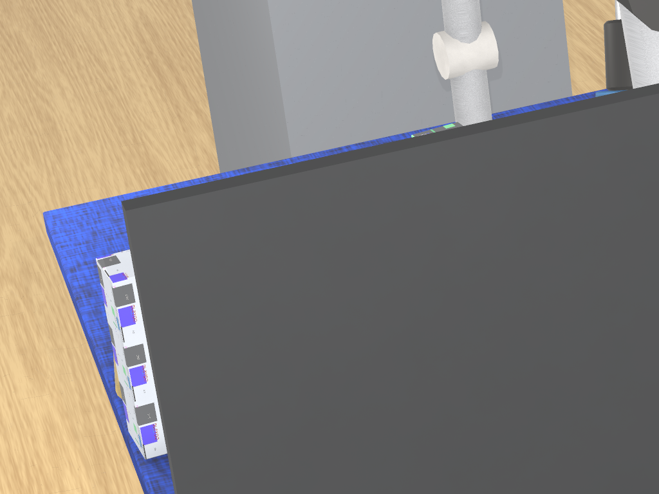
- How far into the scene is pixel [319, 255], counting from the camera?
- Roughly 2.01 m from the viewpoint.
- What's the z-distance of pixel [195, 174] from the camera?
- Roughly 5.46 m.
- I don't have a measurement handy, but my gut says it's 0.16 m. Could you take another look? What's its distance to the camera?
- That's 5.46 m.
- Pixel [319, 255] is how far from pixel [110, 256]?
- The distance is about 0.55 m.
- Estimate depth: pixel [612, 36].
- Roughly 2.52 m from the viewpoint.
